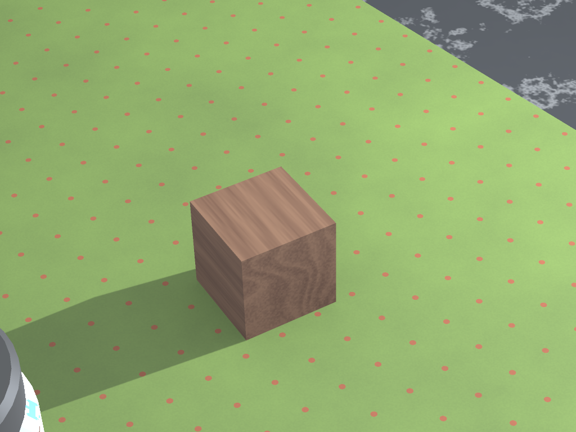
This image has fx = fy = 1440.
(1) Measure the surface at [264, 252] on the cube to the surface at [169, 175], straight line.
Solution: 10.8cm
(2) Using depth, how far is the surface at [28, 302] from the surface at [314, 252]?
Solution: 11.2cm
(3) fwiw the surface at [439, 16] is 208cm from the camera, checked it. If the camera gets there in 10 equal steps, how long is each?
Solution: 20.8cm
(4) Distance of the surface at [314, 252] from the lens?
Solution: 51.3cm
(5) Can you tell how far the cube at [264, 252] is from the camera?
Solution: 49.9cm
